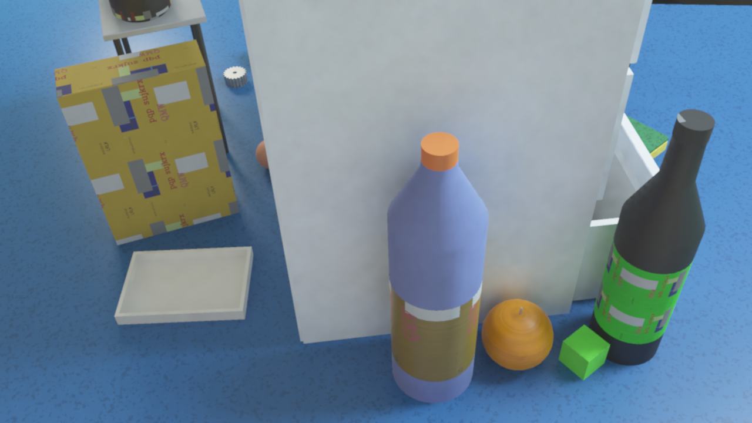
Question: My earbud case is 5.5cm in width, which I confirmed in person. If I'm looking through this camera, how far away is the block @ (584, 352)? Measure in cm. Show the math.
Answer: Physical size ~ 4.5 cm
Endpoints: (567, 338), (600, 365)
Size in pixels = sqrt((600 - 567)**2 + (365 - 338)**2) = 43 px
Focal length ~ 720 px
Depth = focal length * physical size / size in pixels = 720 * 4.5 / 43 = 75.3 cm
